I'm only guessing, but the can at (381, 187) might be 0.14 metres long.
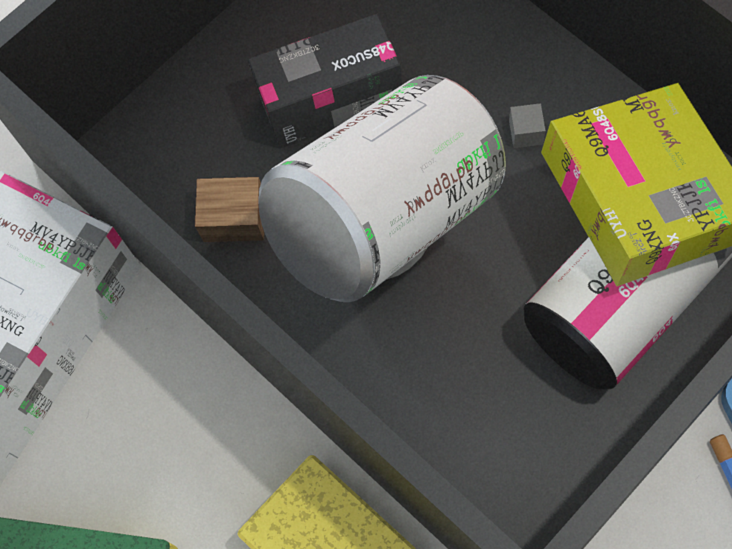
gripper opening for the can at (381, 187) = 0.07 metres
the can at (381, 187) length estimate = 0.13 metres
